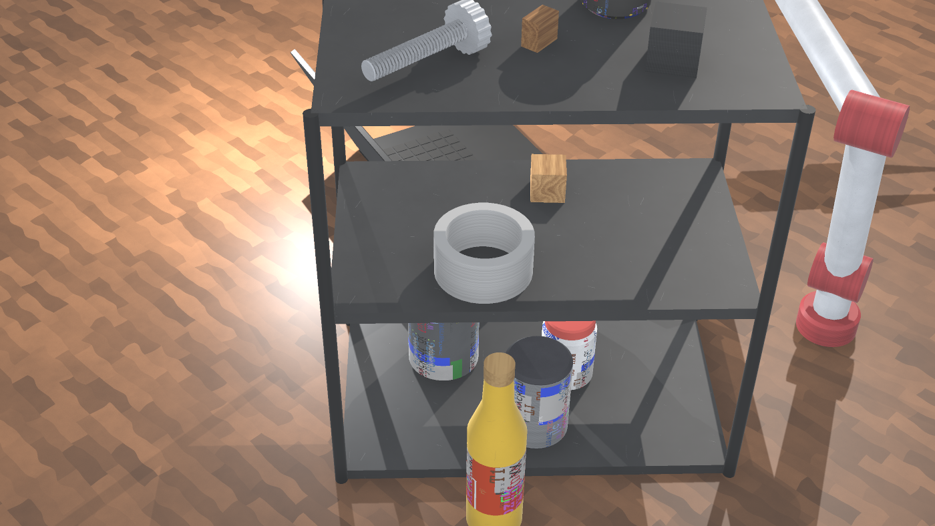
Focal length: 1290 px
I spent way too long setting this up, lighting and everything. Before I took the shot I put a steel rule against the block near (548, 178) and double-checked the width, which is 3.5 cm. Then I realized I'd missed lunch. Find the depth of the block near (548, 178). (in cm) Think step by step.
Actual span = 3.5 cm (as stated)
Edges: (530, 178), (566, 178)
Span in the image = 566 - 530 = 36 px
Distance = focal length · actual span / span in the image = 1290 · 3.5 / 36 = 125.4 cm
